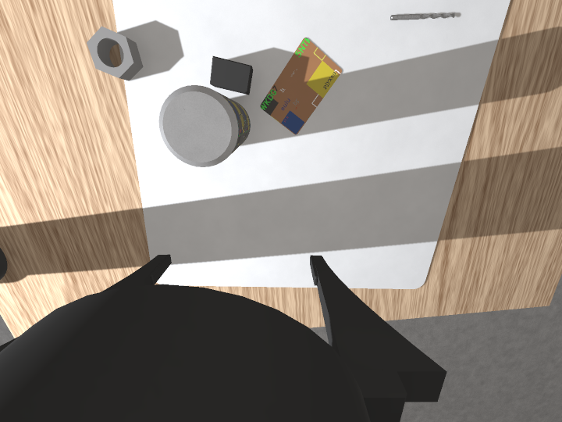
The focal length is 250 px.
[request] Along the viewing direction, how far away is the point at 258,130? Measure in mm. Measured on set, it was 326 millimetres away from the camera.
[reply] That's 326 millimetres.
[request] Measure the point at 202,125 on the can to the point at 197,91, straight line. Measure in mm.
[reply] Straight line: 22 millimetres.
